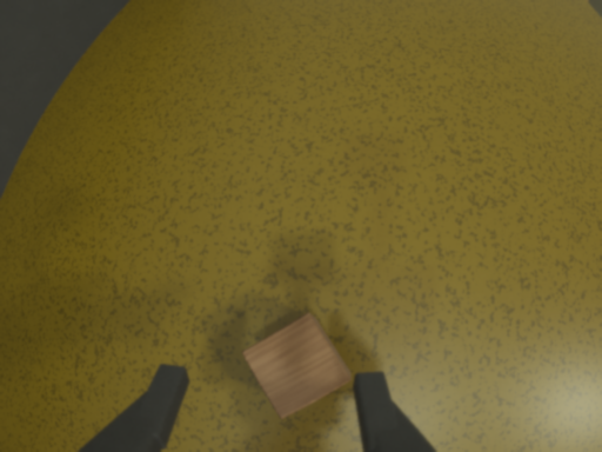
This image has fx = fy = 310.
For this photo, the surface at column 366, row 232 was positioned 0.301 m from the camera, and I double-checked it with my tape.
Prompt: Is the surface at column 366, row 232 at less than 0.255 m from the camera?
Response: No

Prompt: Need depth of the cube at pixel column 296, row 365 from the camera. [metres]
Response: The depth is 0.209 m.

